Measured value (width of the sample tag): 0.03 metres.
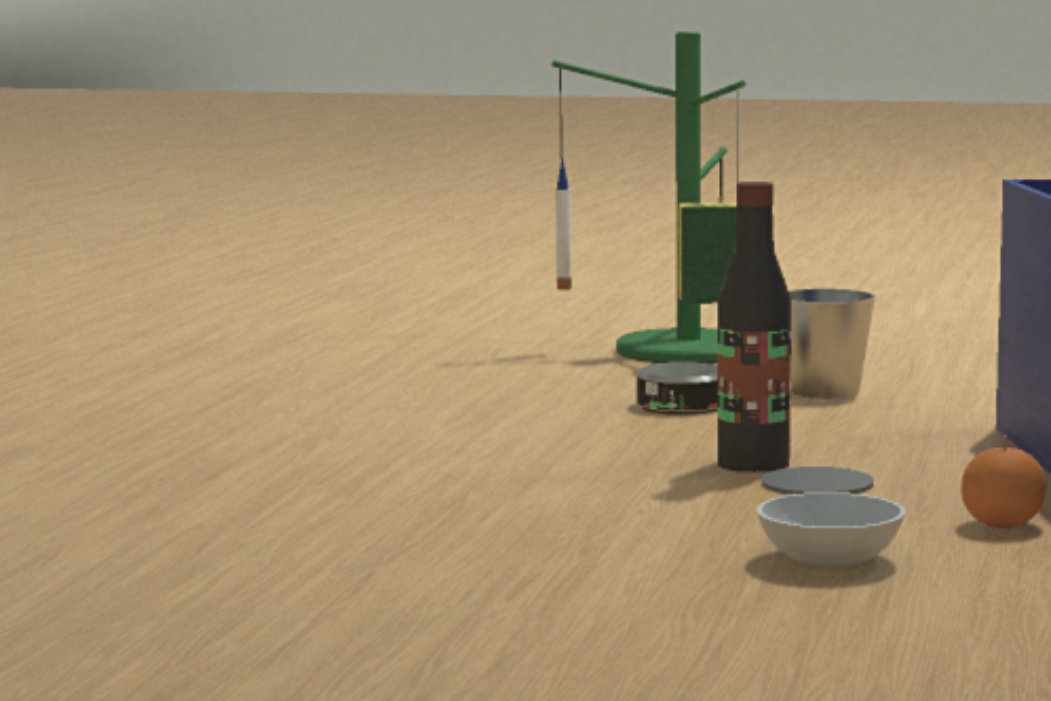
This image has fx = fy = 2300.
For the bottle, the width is 0.06 metres.
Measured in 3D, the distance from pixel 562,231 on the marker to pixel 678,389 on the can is 0.35 metres.
